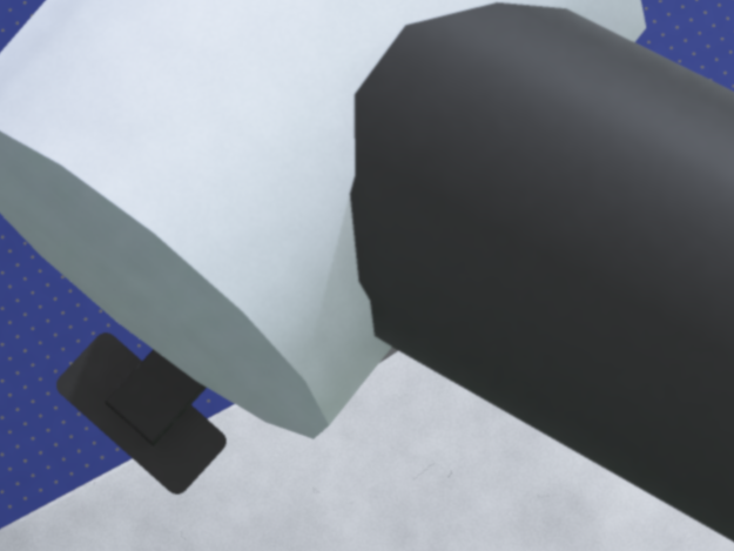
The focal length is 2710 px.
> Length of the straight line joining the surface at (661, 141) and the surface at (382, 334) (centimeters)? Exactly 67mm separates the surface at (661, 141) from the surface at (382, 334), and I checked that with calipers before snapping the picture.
The stated value is 6.7 centimetres.
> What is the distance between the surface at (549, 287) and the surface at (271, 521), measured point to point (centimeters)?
Straight line: 54.9 centimetres.
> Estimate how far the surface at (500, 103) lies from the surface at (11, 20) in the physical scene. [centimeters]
I get 125.8 centimetres.
